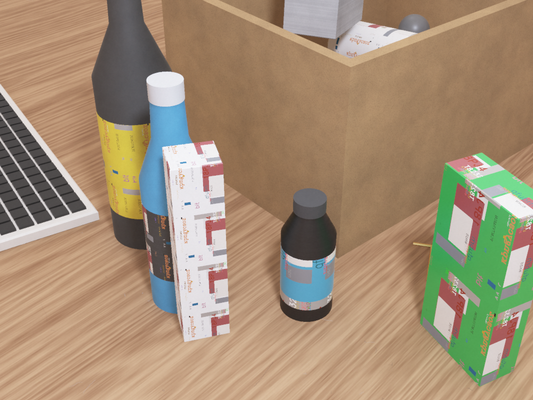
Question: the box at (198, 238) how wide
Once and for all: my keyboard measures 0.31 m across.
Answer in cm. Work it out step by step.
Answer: Depth ≈ 63.1 cm
Opposite edges: (171, 243), (225, 238)
Size in pixels = √((225 - 171)² + (243 - 238)²) = 54 px
Focal length ≈ 750 px
True size = depth · size in pixels / focal length = 63.1 · 54 / 750 = 4.5 cm
